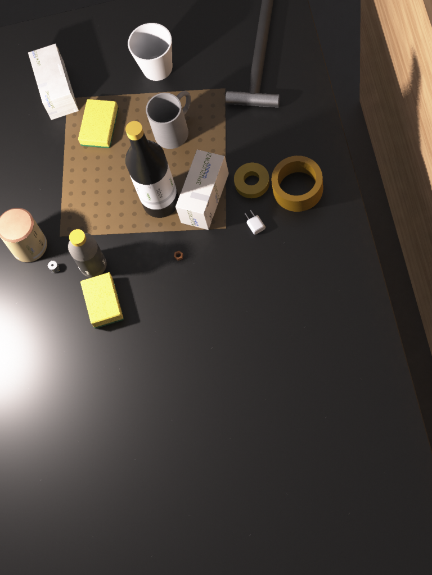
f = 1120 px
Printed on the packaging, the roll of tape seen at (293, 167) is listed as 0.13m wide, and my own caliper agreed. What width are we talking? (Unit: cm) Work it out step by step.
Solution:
Real size ≈ 13.0 cm (given)
There's nothing to calculate: the width is 13.0 cm.
